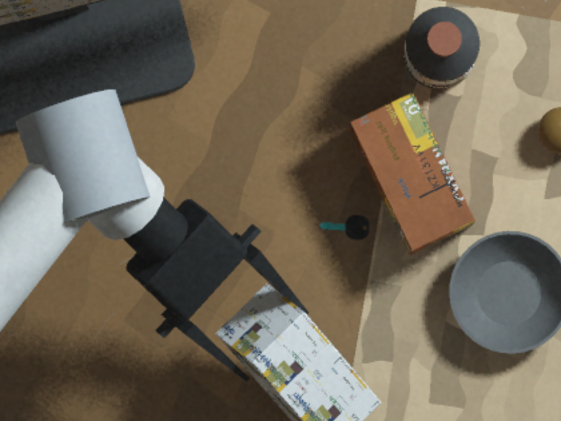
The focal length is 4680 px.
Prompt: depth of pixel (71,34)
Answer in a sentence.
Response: The z-distance from the camera to pixel (71,34) is 4.26 meters.

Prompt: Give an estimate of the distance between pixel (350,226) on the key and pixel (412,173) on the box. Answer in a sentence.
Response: The vector from pixel (350,226) on the key to pixel (412,173) on the box has a length of 0.1 meters.

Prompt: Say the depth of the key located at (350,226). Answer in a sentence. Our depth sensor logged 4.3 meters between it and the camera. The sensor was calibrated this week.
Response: Along the camera's viewing axis, the key located at (350,226) is 4.3 meters out.

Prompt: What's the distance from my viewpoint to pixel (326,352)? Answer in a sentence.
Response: Along the camera's viewing axis, pixel (326,352) is 4.17 meters out.

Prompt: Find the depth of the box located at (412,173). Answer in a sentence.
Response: In camera coordinates, the box located at (412,173) has a depth of 4.23 meters.

